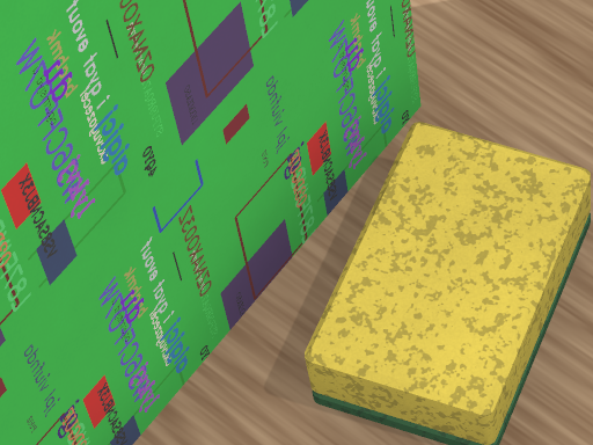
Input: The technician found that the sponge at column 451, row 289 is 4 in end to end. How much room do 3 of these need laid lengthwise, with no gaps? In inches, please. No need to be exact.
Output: 12 in.
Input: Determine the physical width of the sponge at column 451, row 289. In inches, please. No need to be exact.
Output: 3 in.
